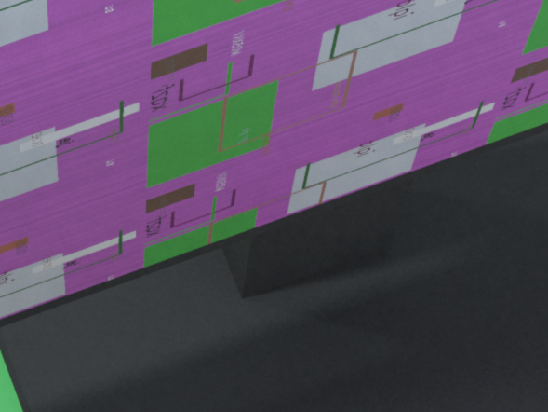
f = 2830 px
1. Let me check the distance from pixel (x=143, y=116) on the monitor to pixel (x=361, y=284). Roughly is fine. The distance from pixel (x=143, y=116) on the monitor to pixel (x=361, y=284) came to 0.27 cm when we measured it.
That 0.27 cm doesn't fit this picture. I'd estimate 0.27m.
